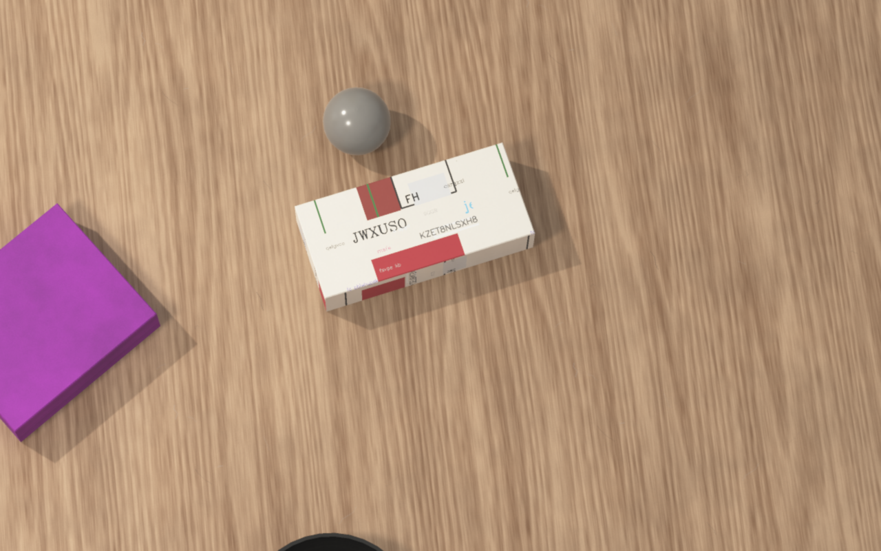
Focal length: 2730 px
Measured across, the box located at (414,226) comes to 0.3 feet.
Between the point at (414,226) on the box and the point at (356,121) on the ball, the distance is 0.3 feet.
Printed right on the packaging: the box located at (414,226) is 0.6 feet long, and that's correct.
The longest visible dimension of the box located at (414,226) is 0.6 feet.
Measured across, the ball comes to 0.2 feet.
